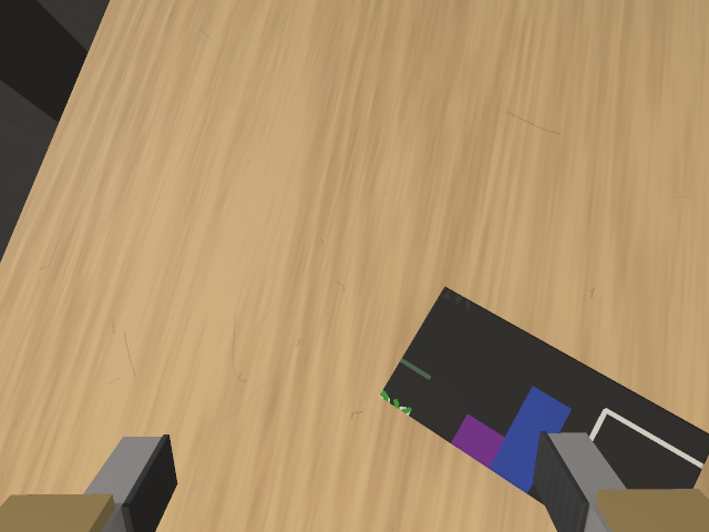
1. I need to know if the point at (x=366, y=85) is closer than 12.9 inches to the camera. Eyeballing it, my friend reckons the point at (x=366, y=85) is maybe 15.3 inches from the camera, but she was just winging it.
yes
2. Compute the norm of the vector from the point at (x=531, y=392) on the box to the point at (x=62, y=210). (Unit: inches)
about 11.2 inches
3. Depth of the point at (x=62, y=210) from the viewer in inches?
about 11.2 inches
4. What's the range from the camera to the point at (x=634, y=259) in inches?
about 8.8 inches
